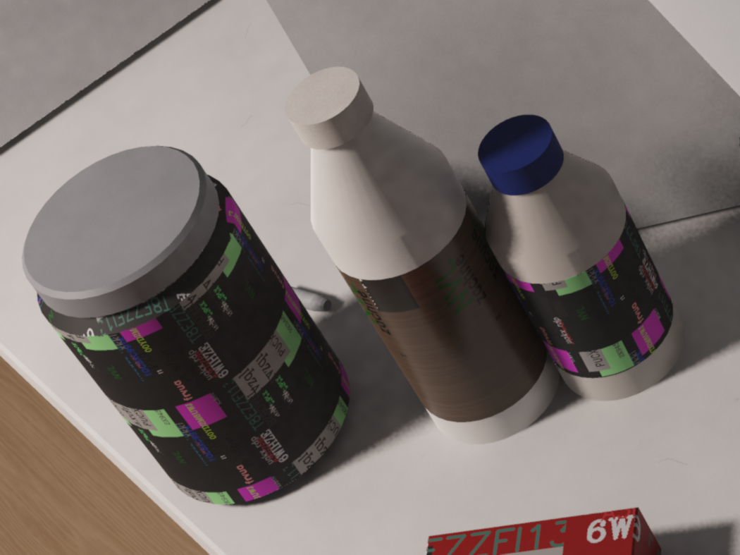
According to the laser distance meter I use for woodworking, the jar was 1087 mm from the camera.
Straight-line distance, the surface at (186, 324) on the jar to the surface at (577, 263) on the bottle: 191 mm.
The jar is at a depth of 1087 mm.
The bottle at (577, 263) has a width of 66 mm.
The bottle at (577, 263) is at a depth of 1065 mm.
